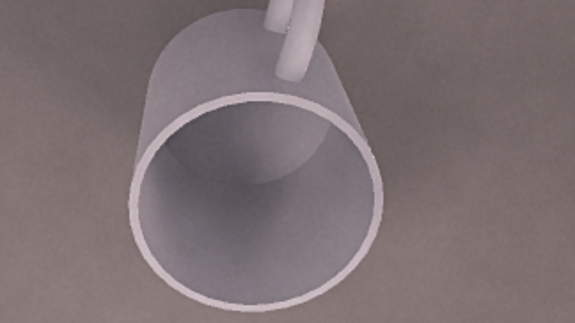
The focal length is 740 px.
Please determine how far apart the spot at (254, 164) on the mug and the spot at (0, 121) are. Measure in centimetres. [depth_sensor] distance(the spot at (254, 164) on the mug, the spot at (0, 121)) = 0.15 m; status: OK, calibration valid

15 cm

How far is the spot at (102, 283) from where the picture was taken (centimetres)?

48.1 cm

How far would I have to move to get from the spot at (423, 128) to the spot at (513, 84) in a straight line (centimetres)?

5.7 cm

